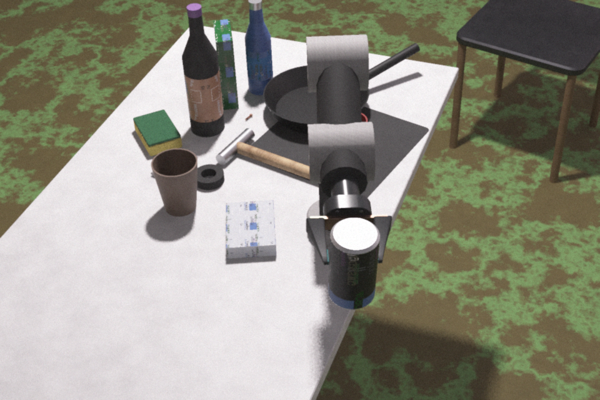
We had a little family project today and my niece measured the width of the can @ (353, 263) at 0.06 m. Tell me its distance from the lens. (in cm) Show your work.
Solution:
Real size ~ 6.0 cm (given)
Endpoints: (329, 262), (377, 264)
Size in the image = sqrt((377 - 329)**2 + (264 - 262)**2) = 48 px
Focal length ~ 940 px
Depth = focal length * real size / size in the image = 940 * 6.0 / 48 = 117.5 cm
